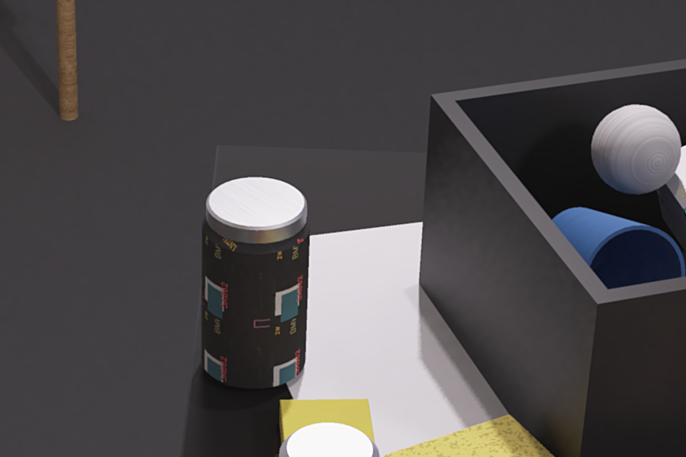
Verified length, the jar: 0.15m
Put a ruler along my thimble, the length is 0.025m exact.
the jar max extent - 0.15m
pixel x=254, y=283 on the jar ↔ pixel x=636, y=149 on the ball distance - 0.29m
